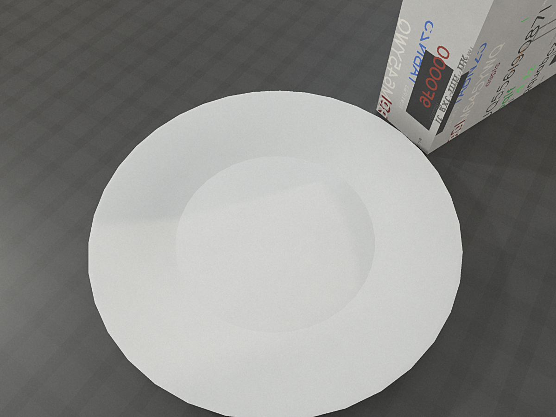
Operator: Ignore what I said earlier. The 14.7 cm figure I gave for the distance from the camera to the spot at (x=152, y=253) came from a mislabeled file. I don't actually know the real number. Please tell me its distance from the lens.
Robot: 28.5 cm.
